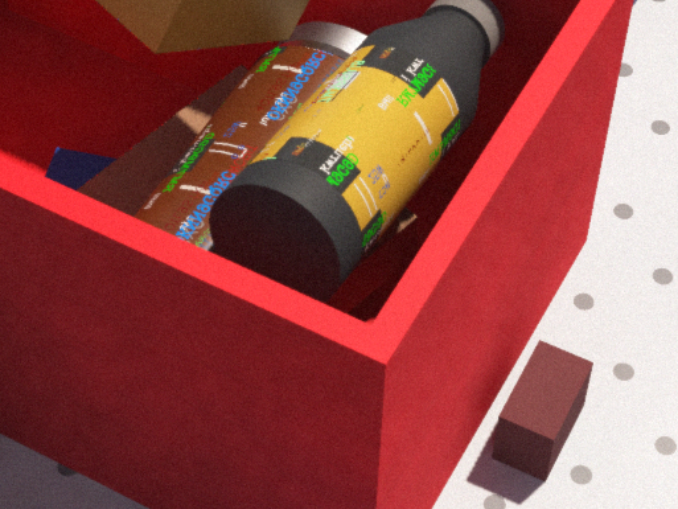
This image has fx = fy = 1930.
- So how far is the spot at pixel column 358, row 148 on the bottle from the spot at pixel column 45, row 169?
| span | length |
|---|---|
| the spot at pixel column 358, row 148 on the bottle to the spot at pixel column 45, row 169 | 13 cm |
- 13 cm
